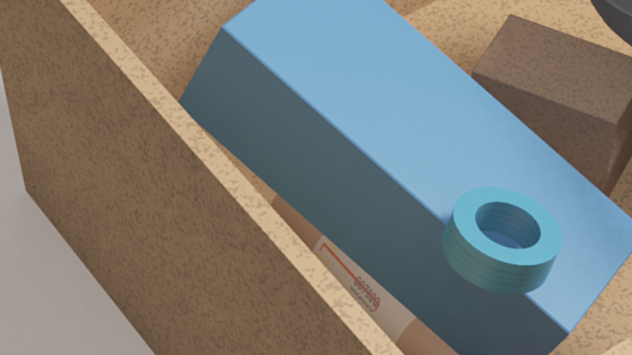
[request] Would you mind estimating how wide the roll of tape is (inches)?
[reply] ~2 inches.
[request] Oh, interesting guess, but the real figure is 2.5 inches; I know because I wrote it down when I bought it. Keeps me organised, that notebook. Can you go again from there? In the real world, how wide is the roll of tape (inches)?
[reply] 2.5 inches.
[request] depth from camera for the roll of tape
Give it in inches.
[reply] ~37.5 inches.
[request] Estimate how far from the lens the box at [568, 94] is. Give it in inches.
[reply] ~46.3 inches.
